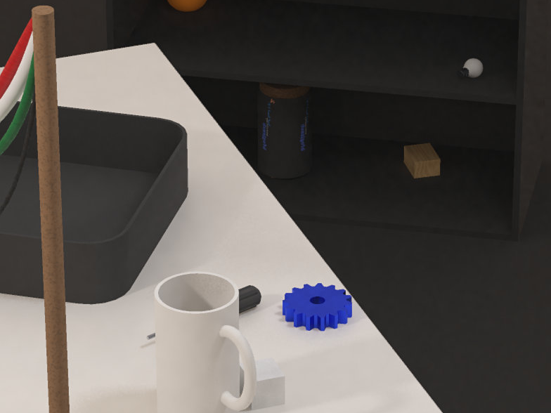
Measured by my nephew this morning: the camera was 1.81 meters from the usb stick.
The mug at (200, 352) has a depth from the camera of 2.61 meters.
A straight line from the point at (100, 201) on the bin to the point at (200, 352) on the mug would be 0.4 meters long.
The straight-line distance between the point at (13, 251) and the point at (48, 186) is 0.41 meters.
